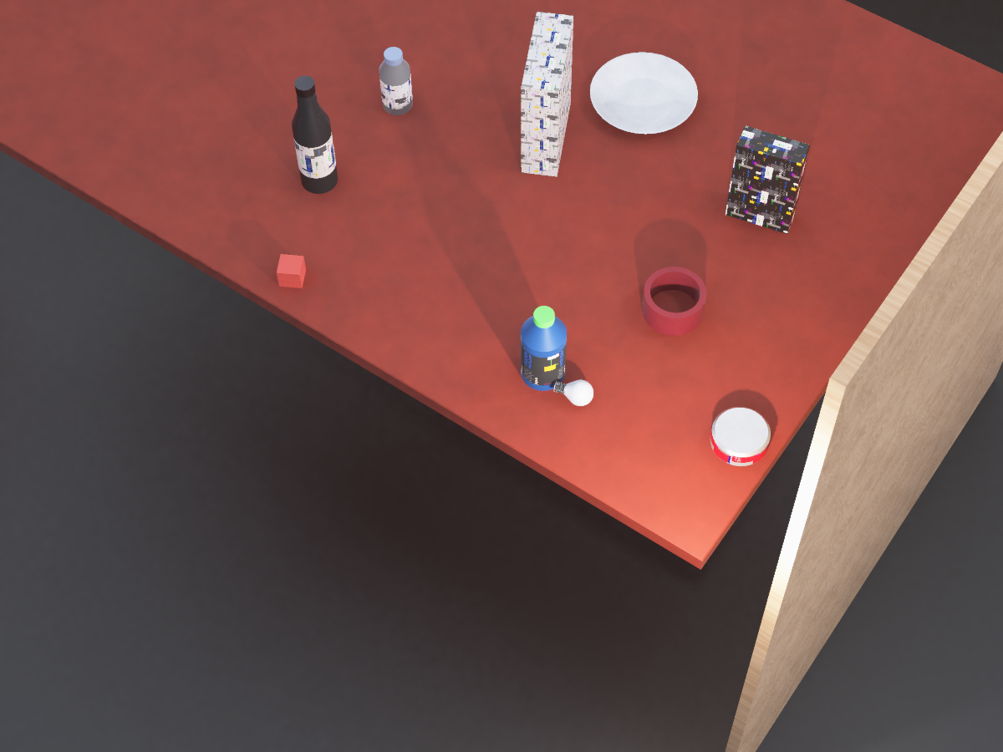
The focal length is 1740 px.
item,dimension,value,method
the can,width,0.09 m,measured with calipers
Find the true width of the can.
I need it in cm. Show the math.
Real size = 9.0 cm (from the question)
Answer: 9.0 cm
